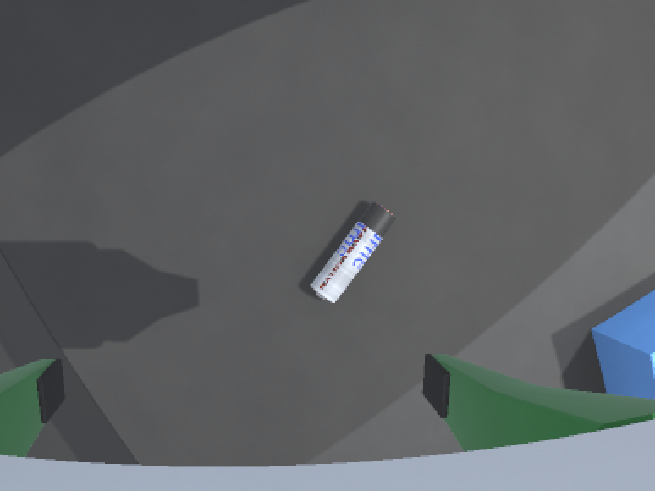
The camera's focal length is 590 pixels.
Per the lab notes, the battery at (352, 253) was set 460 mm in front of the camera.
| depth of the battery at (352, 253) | 460 mm |
